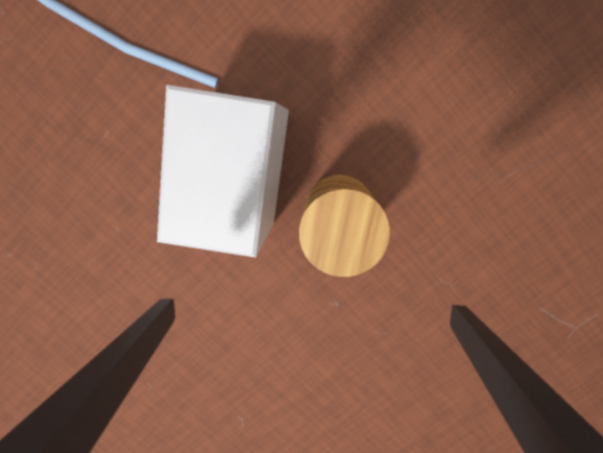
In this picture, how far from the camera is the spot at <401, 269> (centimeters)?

18.9 centimeters

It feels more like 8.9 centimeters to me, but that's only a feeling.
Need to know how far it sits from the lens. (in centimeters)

18.9 centimeters

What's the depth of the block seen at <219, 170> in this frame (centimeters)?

13 centimeters

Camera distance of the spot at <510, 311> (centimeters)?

19.1 centimeters

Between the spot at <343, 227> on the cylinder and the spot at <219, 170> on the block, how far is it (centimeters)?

4.6 centimeters

